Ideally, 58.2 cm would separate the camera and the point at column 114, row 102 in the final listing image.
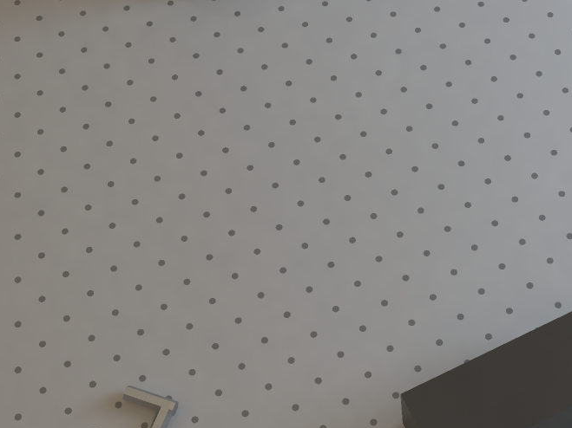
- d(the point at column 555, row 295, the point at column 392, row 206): 9.1 cm
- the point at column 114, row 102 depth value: 80.1 cm
